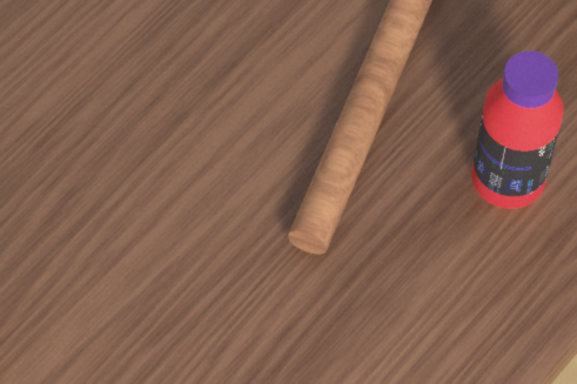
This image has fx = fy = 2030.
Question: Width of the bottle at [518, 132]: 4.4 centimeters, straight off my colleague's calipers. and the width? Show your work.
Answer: True span = 4.4 cm (given)
So the width is 4.4 cm.
